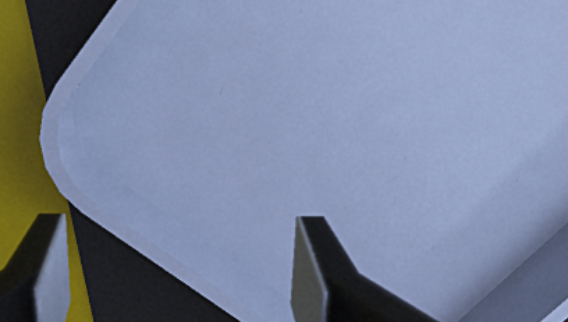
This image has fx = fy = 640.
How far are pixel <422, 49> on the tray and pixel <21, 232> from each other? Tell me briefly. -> Around 19.1 cm, point to point.
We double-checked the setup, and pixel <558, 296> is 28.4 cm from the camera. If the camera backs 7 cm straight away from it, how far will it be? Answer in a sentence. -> Going by the figure you gave, it's 35.4 cm.
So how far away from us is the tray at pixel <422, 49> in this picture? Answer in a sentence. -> The camera is 26.3 cm from the tray at pixel <422, 49>.
